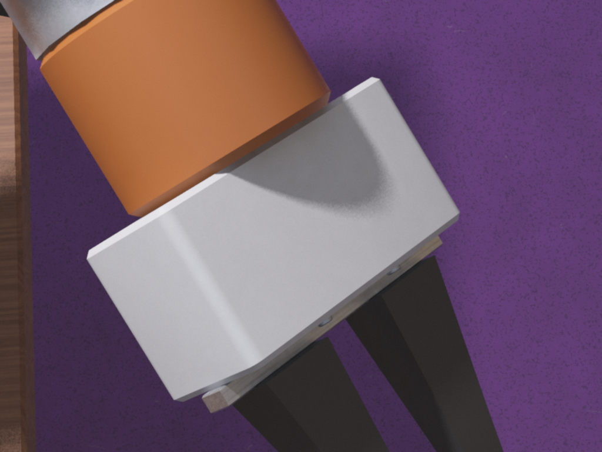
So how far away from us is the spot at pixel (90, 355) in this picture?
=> 130 cm
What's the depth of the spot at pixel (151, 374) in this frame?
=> 130 cm
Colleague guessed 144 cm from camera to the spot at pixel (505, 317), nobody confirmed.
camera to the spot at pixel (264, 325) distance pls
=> 48 cm
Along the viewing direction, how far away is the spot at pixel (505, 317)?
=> 132 cm
